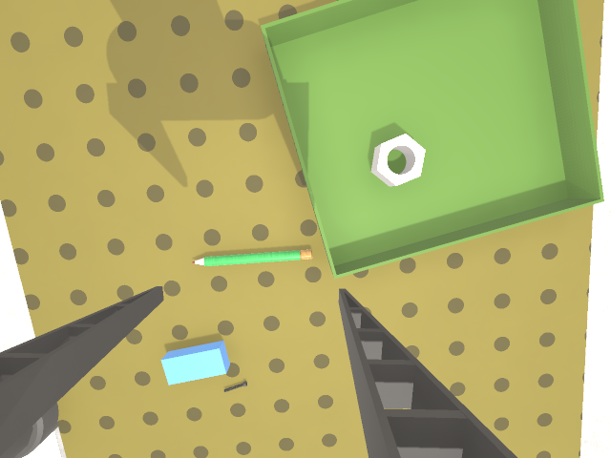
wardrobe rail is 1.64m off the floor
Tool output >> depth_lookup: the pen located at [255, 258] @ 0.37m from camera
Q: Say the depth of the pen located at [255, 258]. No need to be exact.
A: 0.37m
